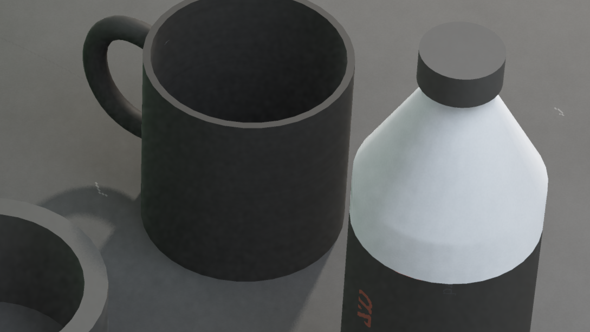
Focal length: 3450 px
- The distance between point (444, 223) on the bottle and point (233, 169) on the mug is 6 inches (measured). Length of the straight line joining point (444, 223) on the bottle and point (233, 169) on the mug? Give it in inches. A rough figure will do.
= 6
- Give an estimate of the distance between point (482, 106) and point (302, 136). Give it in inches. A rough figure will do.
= 6
